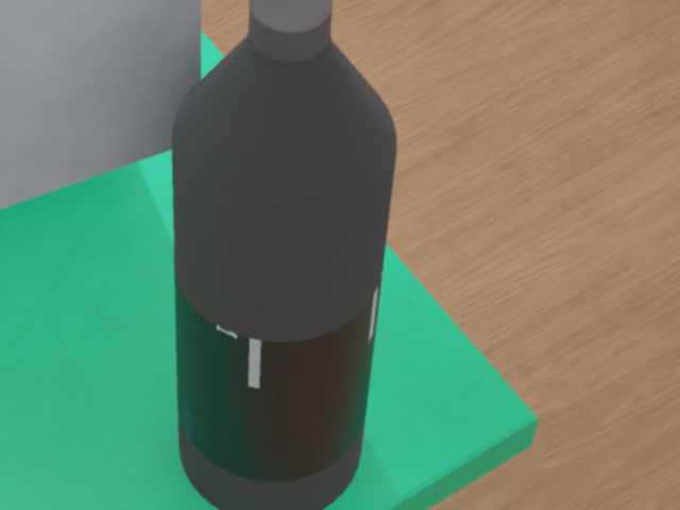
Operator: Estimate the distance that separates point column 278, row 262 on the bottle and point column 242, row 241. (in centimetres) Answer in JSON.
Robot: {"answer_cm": 1.7}
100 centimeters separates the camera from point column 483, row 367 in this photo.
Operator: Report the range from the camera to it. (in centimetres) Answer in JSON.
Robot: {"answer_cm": 100}
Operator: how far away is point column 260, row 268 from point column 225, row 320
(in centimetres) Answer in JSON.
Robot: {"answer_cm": 4.5}
